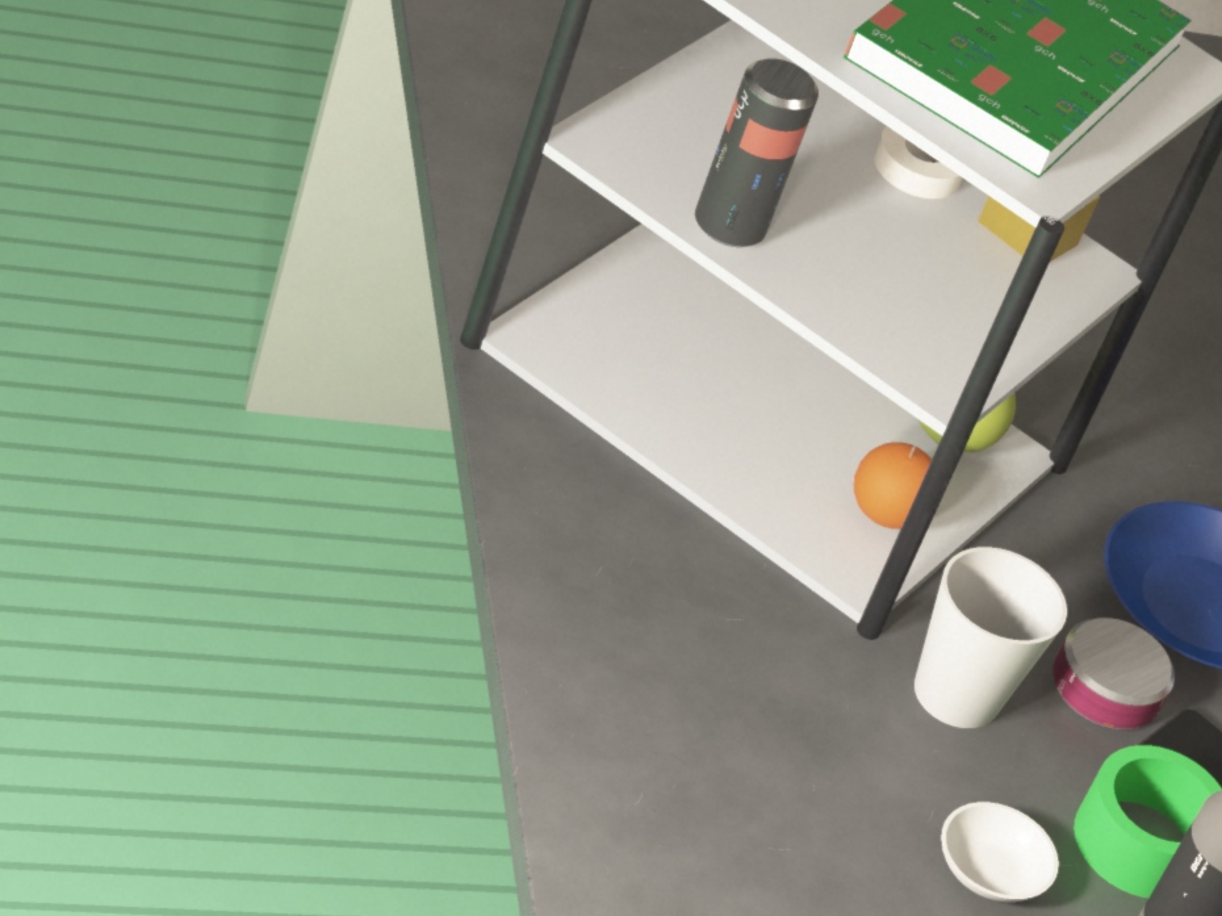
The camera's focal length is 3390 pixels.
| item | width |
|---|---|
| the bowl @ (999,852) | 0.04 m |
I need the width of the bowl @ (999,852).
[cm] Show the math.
Actual size ≈ 4.0 cm, as given
Answer: 4.0 cm
